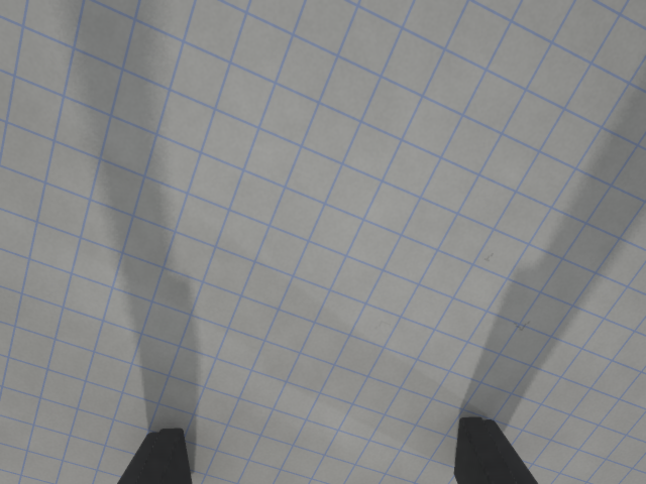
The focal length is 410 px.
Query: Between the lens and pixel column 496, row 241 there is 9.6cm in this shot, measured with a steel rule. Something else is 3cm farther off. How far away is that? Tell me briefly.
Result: Going by the figure you gave, it's 12.6cm.
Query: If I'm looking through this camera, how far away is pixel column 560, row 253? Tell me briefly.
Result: 9.7cm.
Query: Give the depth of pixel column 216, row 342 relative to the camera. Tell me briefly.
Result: Depth: 10.3cm.
